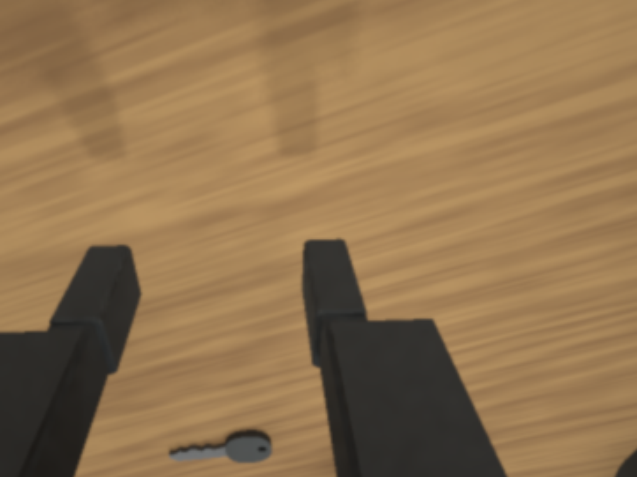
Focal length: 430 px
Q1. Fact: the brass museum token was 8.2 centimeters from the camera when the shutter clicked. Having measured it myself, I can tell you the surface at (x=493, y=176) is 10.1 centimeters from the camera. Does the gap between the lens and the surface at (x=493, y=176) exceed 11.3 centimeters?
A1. No.

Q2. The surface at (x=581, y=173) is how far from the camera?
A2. 10.3 centimeters.

